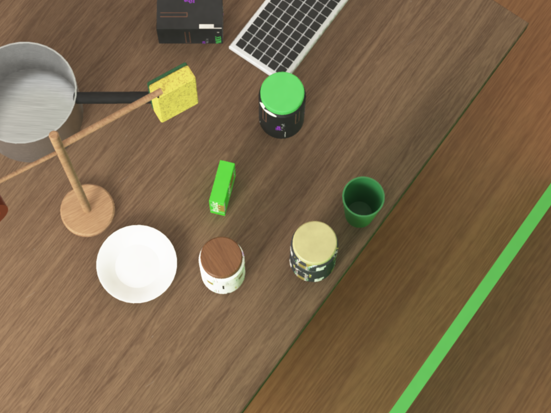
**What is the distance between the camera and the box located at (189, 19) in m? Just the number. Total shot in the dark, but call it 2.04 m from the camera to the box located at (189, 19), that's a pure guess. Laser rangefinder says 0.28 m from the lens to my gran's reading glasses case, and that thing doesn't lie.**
2.47

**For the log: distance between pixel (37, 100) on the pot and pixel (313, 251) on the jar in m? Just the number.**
0.63

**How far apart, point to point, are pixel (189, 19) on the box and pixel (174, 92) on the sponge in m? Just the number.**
0.37

